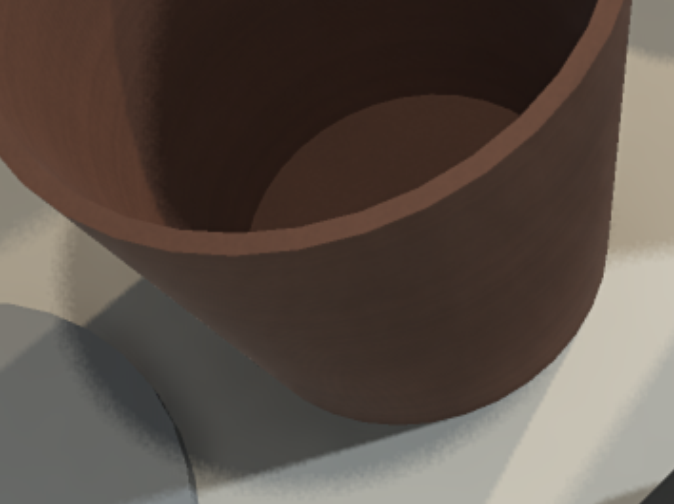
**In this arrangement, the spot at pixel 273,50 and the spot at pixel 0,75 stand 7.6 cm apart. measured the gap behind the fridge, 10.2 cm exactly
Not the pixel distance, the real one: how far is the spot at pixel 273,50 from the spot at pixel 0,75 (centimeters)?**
7.6 cm

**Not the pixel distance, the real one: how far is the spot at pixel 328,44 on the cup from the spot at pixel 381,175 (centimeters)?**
2.8 cm

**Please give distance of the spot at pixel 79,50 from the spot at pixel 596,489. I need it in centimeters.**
11.7 cm

